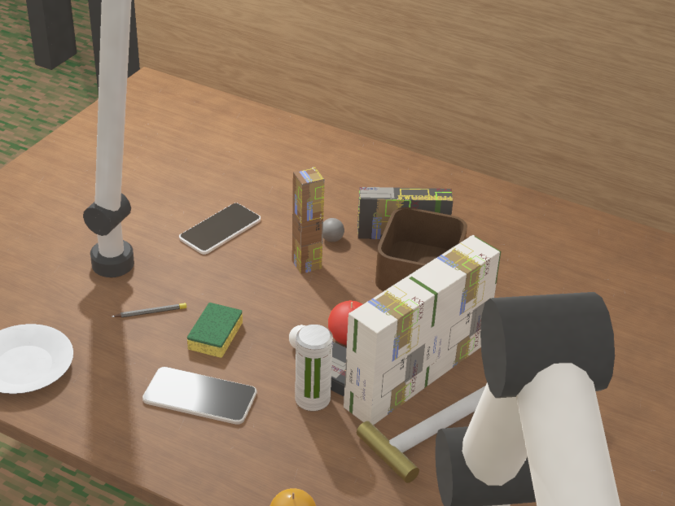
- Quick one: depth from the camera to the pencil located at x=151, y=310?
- 189 cm
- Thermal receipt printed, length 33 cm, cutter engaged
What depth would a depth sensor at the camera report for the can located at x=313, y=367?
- 167 cm
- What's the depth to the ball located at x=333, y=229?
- 203 cm
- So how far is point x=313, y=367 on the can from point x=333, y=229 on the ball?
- 41 cm
